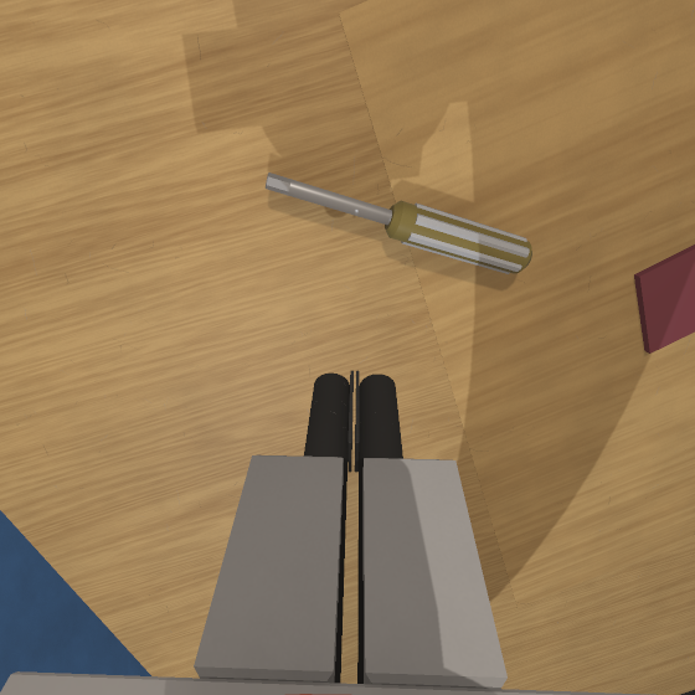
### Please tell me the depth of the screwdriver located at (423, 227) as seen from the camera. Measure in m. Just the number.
0.178

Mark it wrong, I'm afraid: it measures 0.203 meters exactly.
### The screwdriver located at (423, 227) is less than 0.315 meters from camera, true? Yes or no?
yes

